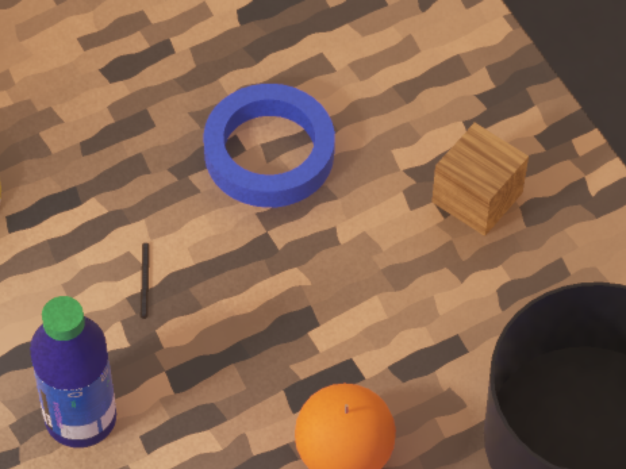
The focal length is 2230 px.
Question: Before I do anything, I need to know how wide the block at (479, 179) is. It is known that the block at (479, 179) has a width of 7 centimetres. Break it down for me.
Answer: True span = 7.0 cm (from the question)
There's nothing to calculate: the width is 7.0 cm.
